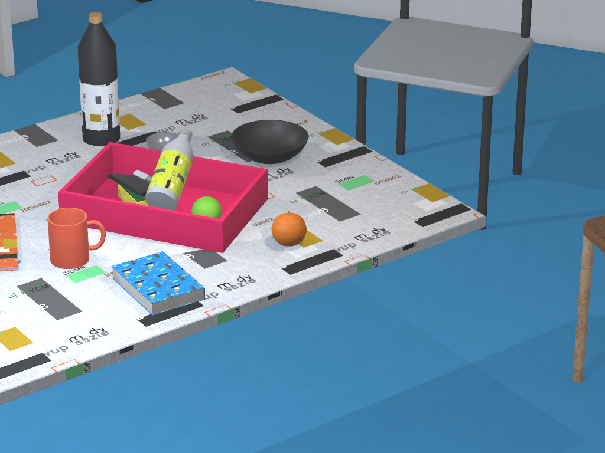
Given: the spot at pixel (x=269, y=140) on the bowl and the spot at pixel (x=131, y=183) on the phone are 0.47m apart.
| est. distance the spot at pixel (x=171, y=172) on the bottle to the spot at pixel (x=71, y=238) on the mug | 0.28m. |
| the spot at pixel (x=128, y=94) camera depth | 7.05m. |
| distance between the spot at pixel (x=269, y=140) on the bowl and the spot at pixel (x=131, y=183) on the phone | 0.47m. |
